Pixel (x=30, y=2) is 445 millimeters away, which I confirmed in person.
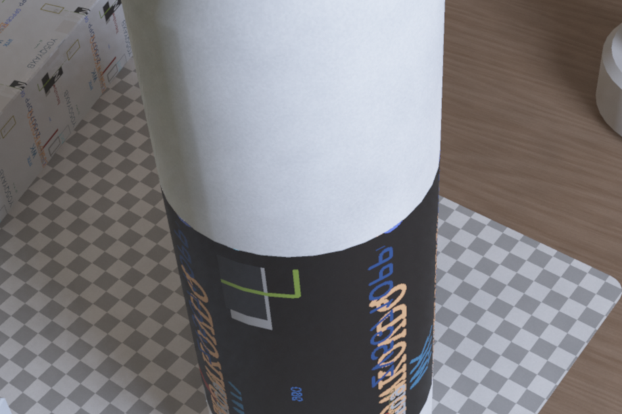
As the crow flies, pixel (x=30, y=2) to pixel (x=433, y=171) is 237 millimeters.
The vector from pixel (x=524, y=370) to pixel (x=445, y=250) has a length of 54 millimeters.
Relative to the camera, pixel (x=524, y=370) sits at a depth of 364 millimeters.
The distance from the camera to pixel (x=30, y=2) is 445 millimeters.
